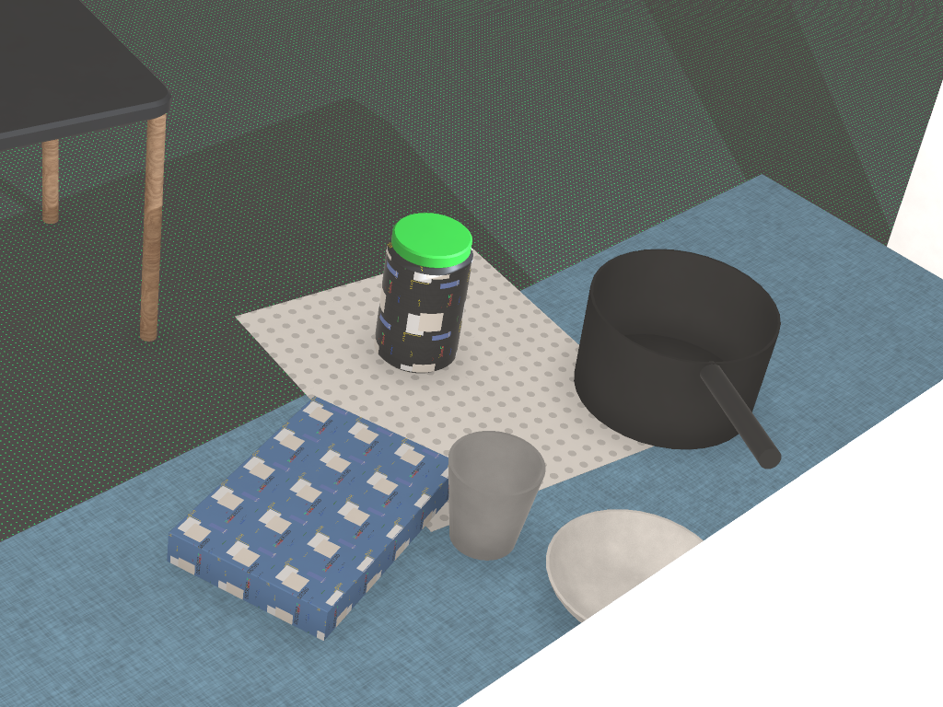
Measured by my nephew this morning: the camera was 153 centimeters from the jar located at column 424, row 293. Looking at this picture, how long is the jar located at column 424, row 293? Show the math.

Depth = 153.0 cm (as stated)
Opposite edges: (412, 372), (435, 214)
Size in pixels = √((435 − 412)² + (372 − 214)²) = 160 px
Focal length ≈ 1800 px
True size = depth × size in pixels ÷ focal length = 153.0 × 160 ÷ 1800 = 13.6 cm
